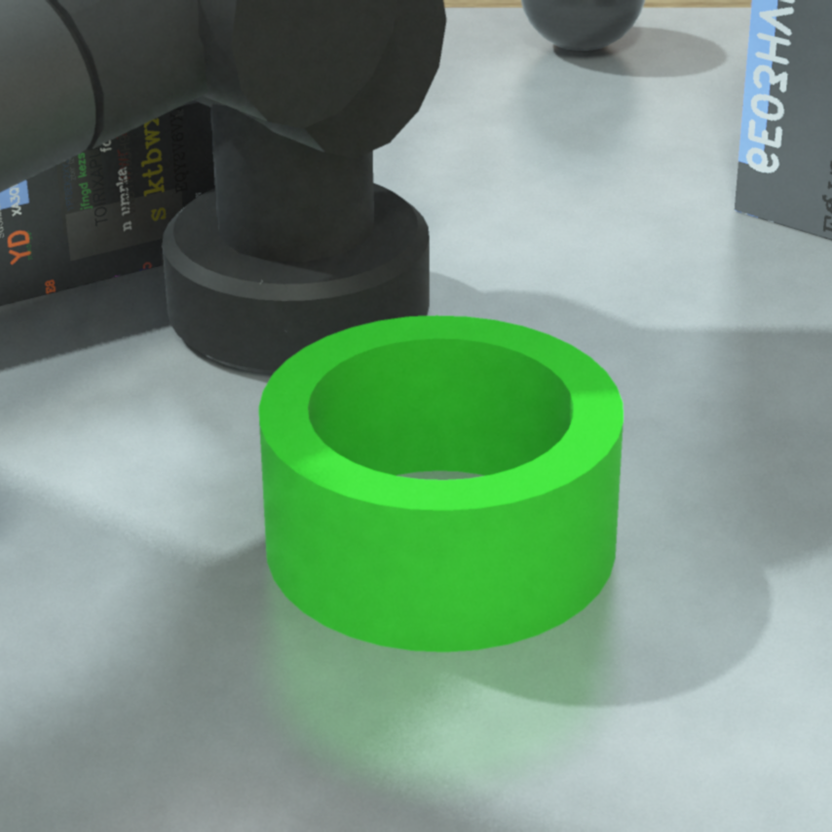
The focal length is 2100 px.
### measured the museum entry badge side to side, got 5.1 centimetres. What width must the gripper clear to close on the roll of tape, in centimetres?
around 10 centimetres

